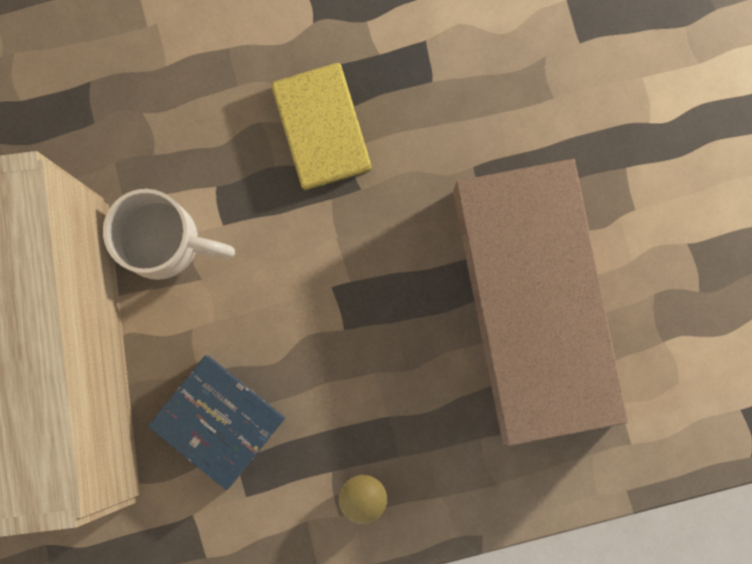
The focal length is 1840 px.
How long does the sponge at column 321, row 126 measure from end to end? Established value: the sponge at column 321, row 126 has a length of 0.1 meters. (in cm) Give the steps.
Real size = 10.0 cm, as given
No estimate is needed, so the answer is 10.0 cm.
